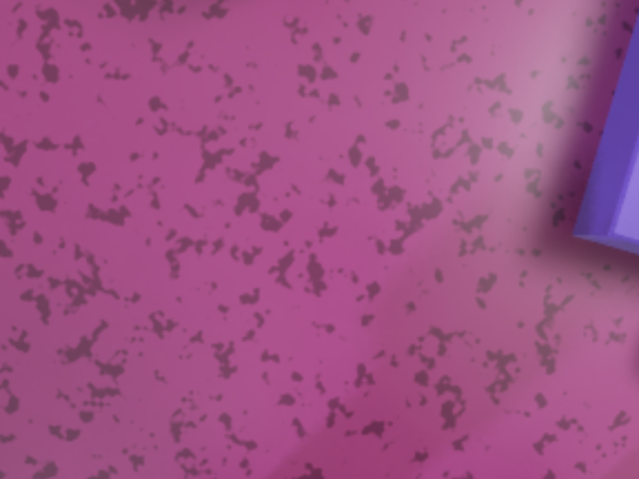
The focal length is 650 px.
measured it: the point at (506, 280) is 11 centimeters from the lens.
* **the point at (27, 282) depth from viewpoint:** 12 centimeters.
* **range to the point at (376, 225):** 11 centimeters.
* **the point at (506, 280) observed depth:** 11 centimeters.
